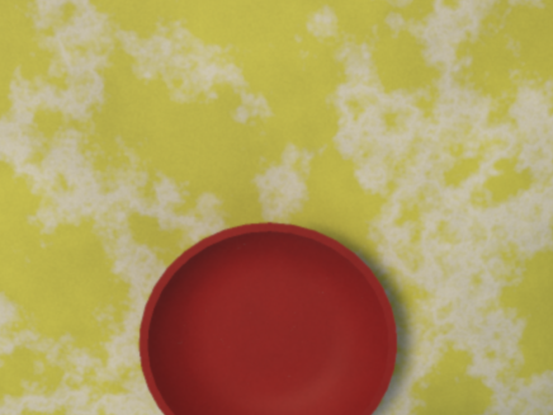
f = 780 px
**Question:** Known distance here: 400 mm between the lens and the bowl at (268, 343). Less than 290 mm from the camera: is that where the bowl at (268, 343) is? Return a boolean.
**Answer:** False

